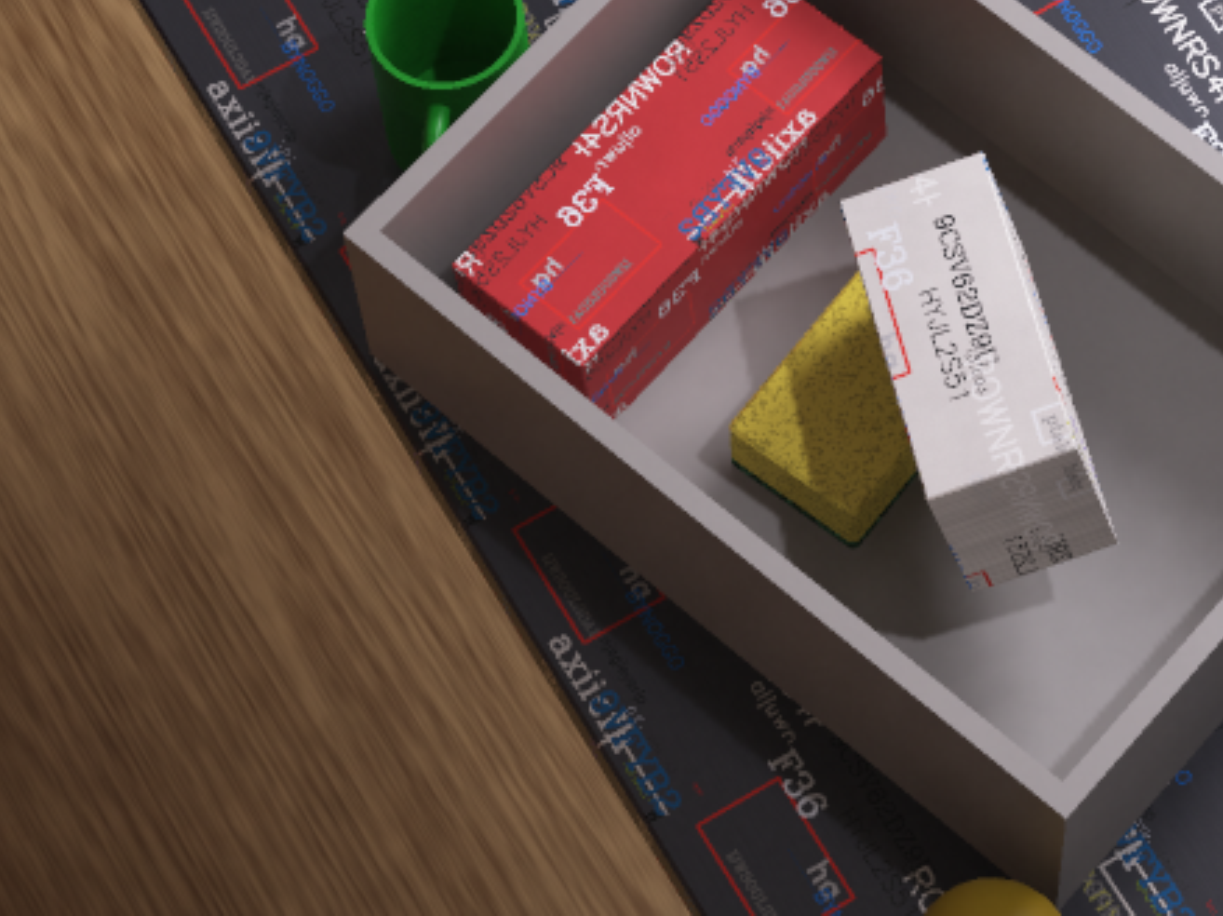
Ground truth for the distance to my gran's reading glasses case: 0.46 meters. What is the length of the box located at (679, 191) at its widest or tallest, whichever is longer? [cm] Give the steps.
Distance from the camera: about 198.8 cm
Edge pixels: (528, 347), (842, 29)
Apparent span = sqrt((842 - 528)^2 + (347 - 29)^2) = 447 px
Focal length: about 4750 px
True span = distance from the camera * apparent span / focal length = 198.8 * 447 / 4750 = 18.7 cm
